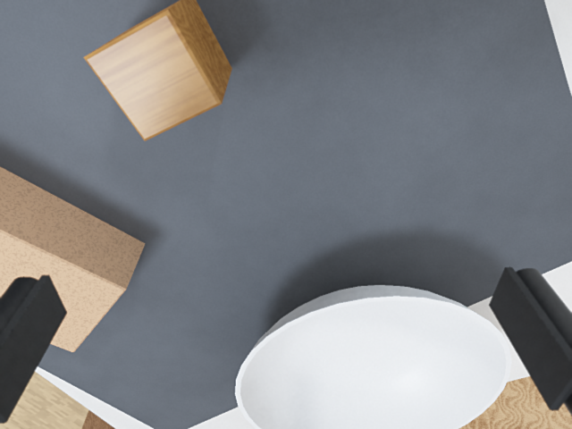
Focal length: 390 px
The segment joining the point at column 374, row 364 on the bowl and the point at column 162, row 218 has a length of 18.9 cm.
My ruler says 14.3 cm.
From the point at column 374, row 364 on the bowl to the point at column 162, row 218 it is 14.3 cm.
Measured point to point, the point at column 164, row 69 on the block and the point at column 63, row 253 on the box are 8.3 cm apart.
